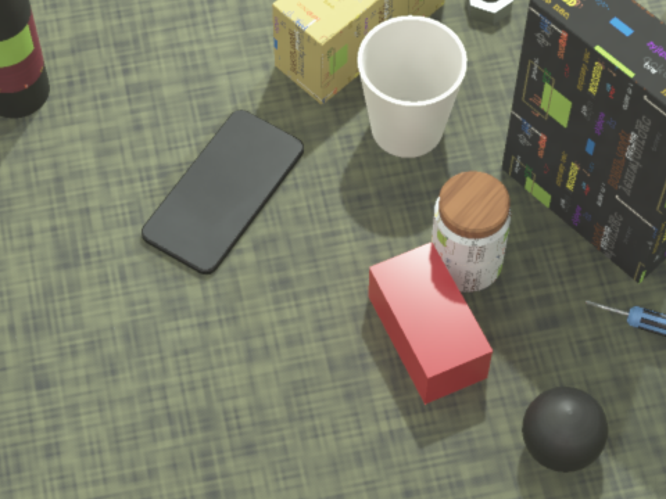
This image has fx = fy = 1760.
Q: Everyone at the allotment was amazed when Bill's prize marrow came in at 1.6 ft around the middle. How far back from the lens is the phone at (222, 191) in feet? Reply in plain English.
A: The z-distance from the camera to the phone at (222, 191) is 5 ft.
